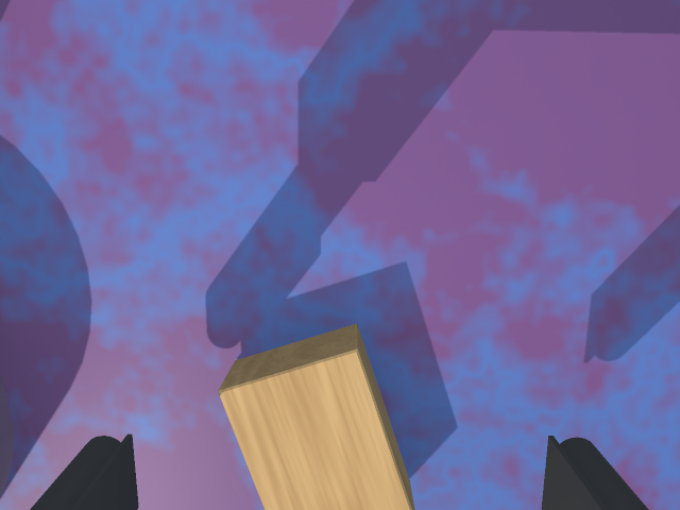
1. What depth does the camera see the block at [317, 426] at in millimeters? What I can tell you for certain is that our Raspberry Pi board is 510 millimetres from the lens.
Its depth is about 134 millimetres.
